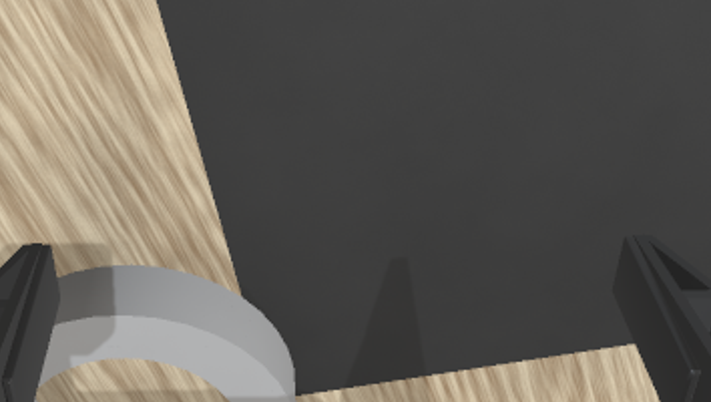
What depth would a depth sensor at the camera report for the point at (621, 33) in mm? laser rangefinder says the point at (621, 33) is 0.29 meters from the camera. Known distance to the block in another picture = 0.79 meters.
290mm
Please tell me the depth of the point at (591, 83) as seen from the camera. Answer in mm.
299mm
